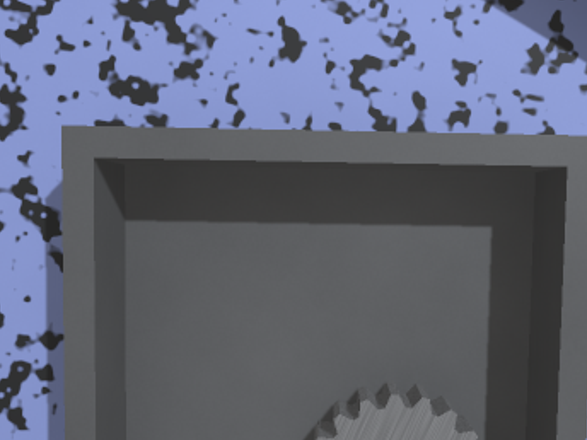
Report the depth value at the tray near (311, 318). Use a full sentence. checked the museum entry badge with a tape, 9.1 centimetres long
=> Seen from the camera, the tray near (311, 318) lies at a depth of 18.3 centimetres.
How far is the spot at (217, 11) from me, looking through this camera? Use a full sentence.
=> The spot at (217, 11) is at a depth of 18.6 centimetres.
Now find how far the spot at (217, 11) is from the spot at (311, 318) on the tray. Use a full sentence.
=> Measured in 3D, the distance from the spot at (311, 318) on the tray to the spot at (217, 11) is 9 centimetres.
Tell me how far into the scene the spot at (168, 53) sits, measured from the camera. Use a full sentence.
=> The range from the camera to the spot at (168, 53) is 18.7 centimetres.
